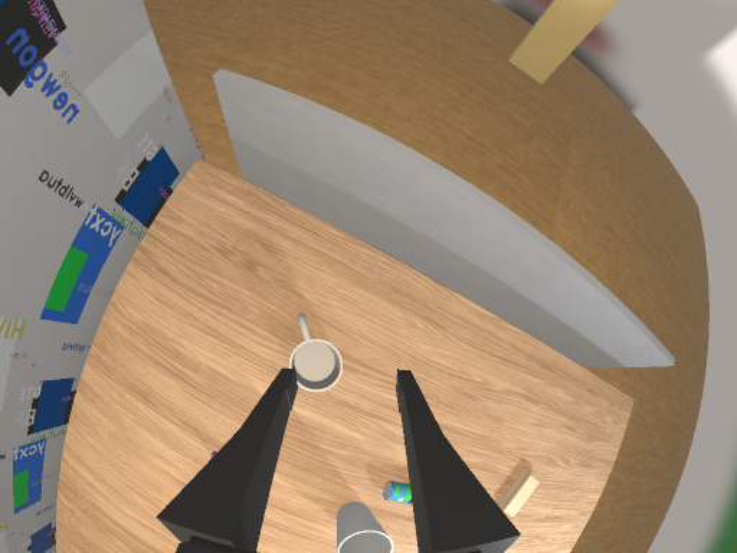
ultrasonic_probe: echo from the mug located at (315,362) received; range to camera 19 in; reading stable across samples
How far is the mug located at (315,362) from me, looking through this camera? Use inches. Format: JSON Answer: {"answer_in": 19}
